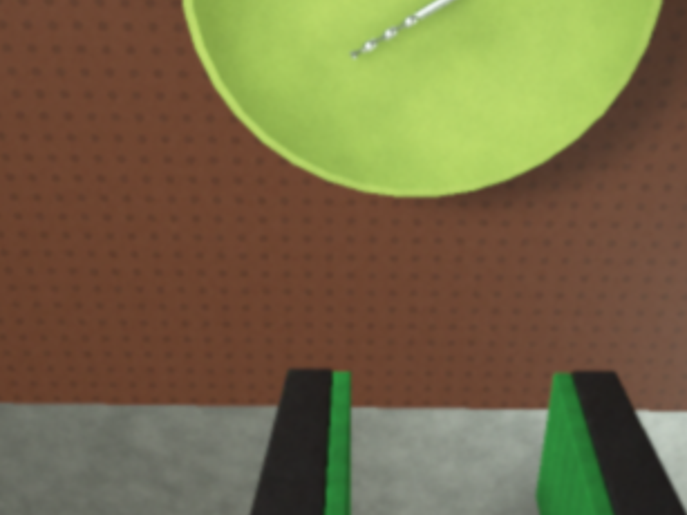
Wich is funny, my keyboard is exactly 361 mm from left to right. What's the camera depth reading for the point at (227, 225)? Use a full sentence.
The distance between the lens and the point at (227, 225) is 372 mm.
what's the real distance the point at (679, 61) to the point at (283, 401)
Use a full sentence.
A straight line from the point at (679, 61) to the point at (283, 401) would be 292 mm long.
